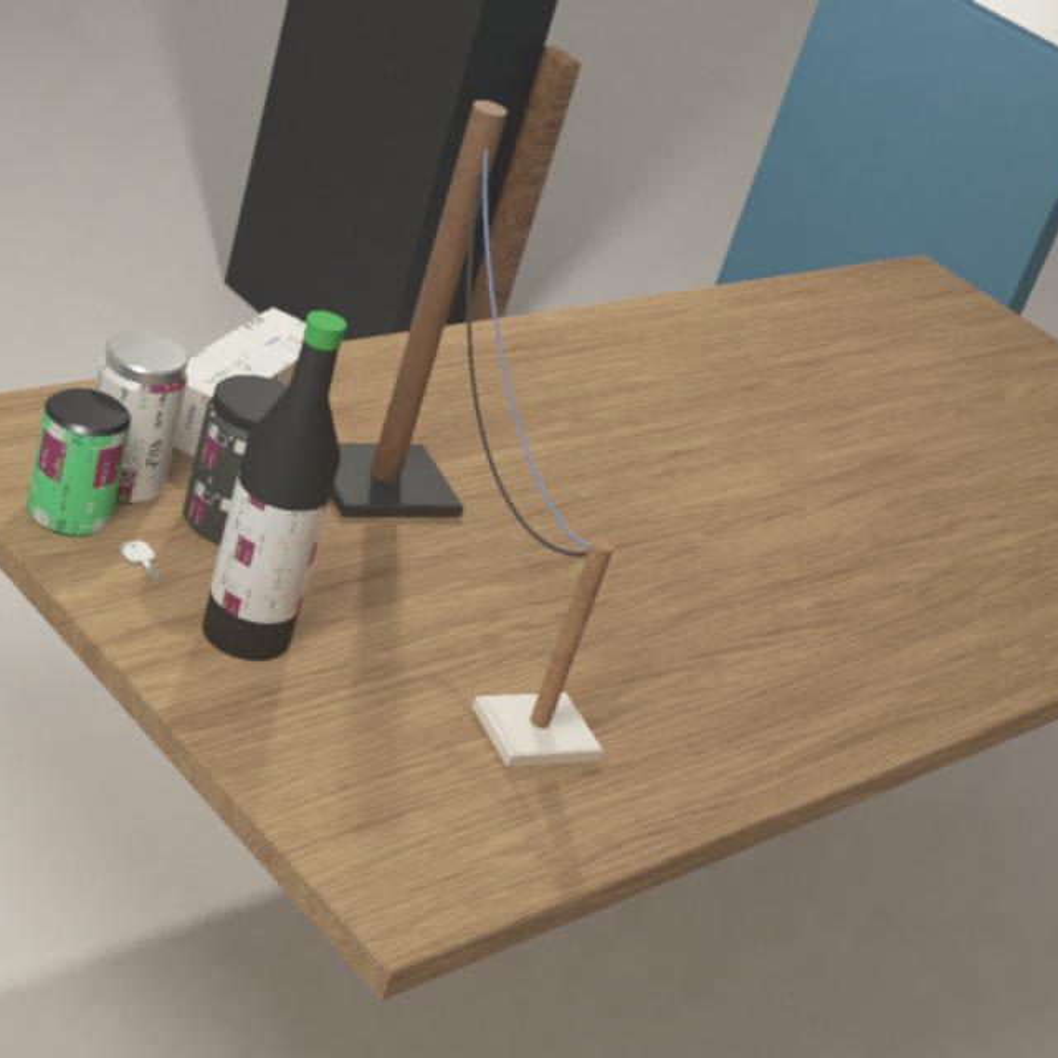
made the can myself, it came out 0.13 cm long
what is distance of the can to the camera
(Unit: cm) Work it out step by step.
0.13 cm can't be right, so I'll go by the picture.
True size ≈ 12.6 cm
Edges: (63, 534), (92, 390)
Size in pixels = √((92 − 63)² + (534 − 390)²) = 147 px
Focal length ≈ 2080 px
Depth = focal length × true size ÷ size in pixels = 2080 × 12.6 ÷ 147 = 178.3 cm
